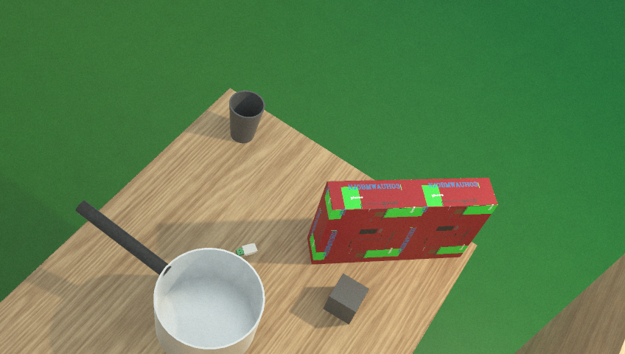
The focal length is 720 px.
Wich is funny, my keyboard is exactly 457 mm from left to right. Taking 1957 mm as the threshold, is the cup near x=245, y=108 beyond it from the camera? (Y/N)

N

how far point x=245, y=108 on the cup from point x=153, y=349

494 mm

